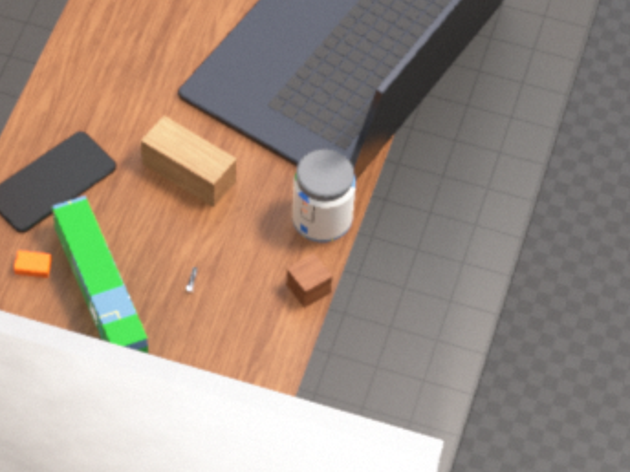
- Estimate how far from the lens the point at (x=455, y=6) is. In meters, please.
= 2.43
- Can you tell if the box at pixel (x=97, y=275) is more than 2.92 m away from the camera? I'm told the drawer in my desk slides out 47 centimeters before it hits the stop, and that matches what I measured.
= nope
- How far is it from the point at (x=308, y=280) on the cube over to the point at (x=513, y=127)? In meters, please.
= 0.35
